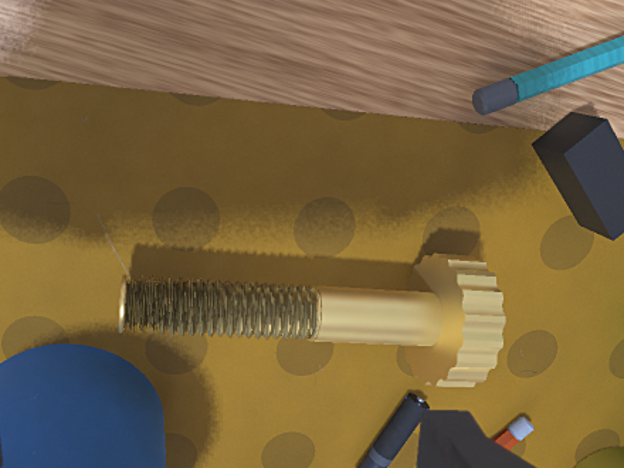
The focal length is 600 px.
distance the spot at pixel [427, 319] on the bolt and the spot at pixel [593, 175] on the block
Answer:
About 7.9 centimeters, straight-line.
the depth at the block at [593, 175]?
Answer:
I'd say 22.4 centimeters.
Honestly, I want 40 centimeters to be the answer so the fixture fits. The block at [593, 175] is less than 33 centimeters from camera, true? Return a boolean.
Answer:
True
